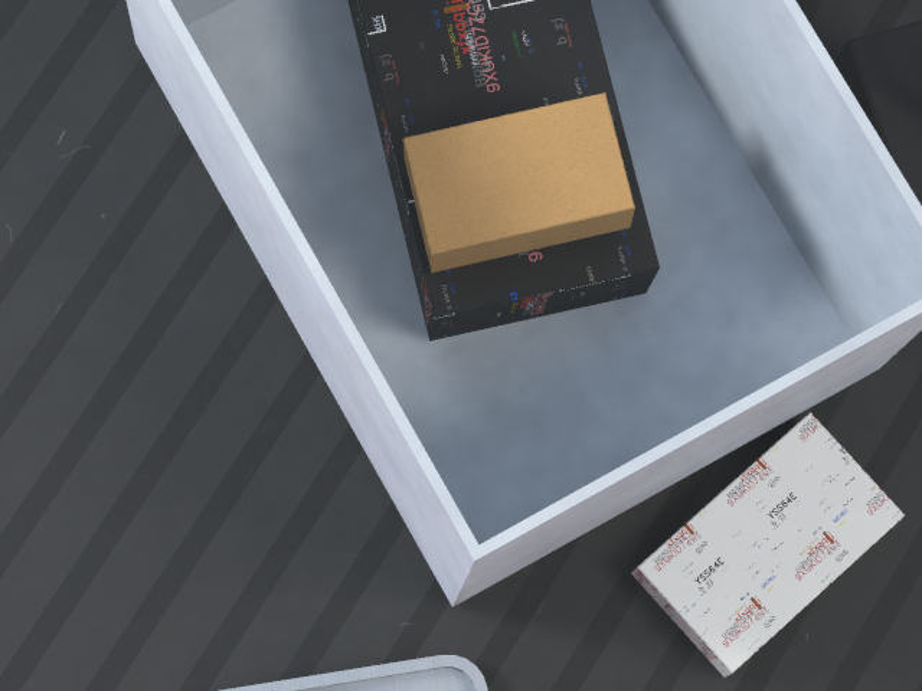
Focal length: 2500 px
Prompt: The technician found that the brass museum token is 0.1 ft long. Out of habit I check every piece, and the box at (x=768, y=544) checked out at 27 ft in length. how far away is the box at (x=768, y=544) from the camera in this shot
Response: Depth: 4.8 ft.

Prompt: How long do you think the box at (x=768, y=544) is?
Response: It looks closer to 0.5 ft, so I'd double-check that 27 ft.

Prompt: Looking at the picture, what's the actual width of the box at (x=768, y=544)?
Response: Looks like 0.3 ft.

